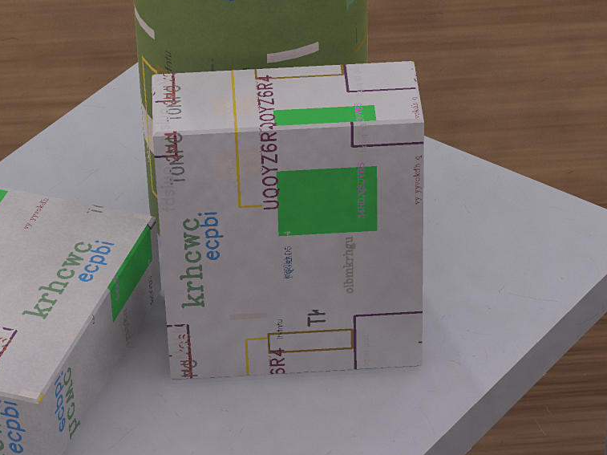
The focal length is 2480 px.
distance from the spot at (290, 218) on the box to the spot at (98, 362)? 0.07 meters.
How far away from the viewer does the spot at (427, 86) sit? 1.284 meters.
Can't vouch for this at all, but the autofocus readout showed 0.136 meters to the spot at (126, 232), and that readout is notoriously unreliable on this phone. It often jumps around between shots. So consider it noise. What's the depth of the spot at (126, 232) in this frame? 0.698 meters.
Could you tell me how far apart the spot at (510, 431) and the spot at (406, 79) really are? 0.422 meters.
